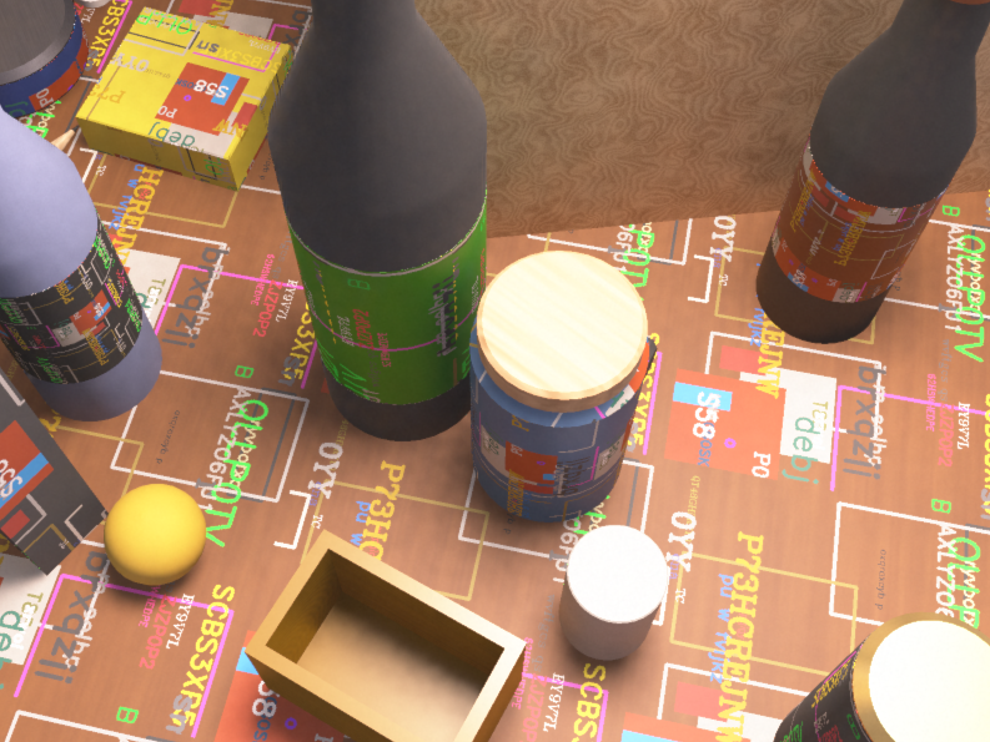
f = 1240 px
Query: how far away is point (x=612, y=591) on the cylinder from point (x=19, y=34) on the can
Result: 42.4 cm
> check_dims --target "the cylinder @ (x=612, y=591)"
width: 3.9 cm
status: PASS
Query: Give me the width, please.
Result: 3.9 cm
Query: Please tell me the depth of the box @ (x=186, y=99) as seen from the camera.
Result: 66.2 cm
